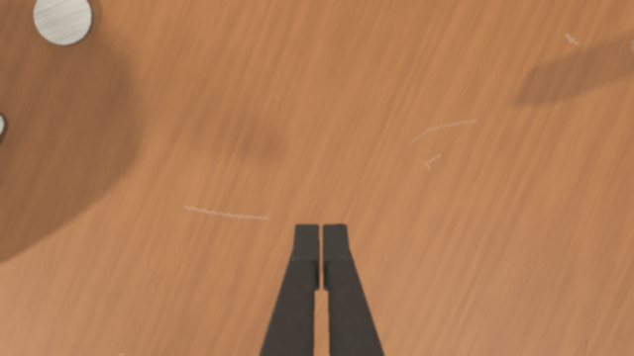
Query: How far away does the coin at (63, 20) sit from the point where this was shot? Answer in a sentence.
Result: The coin at (63, 20) sits about 6.3 in away.
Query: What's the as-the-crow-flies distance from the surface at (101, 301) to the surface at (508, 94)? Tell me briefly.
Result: roughly 6.7 in
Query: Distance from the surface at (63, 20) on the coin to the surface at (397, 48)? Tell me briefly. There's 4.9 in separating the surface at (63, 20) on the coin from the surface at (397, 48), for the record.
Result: Straight line: 4.9 in.
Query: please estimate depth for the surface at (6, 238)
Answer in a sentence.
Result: It's 6.8 in away.
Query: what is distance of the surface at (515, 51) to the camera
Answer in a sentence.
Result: The camera is 6.8 in from the surface at (515, 51).
